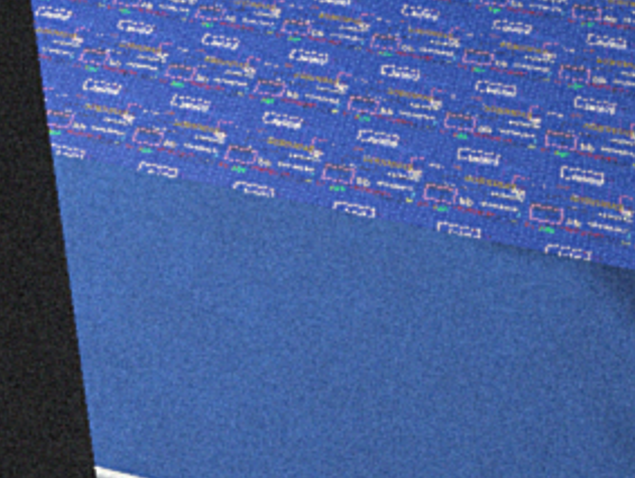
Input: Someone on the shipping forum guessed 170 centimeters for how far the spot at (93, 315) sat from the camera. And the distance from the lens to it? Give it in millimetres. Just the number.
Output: 755
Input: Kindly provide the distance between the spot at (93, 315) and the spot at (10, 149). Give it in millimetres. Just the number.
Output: 442
